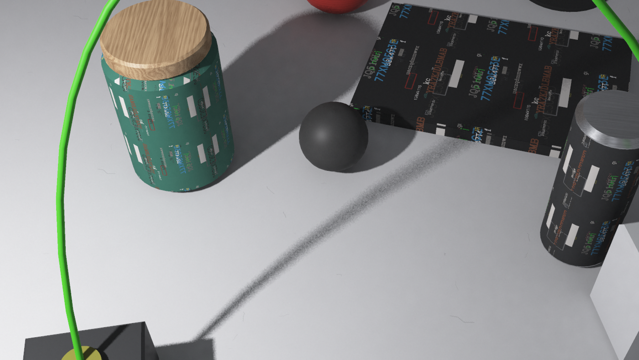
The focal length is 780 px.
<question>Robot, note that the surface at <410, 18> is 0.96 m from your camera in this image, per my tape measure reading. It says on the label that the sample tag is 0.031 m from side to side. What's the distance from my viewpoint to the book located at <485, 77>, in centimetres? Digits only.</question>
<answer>88.3</answer>
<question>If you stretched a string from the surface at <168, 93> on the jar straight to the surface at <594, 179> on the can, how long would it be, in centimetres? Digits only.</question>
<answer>37.2</answer>
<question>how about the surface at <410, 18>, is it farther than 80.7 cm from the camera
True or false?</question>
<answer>True</answer>
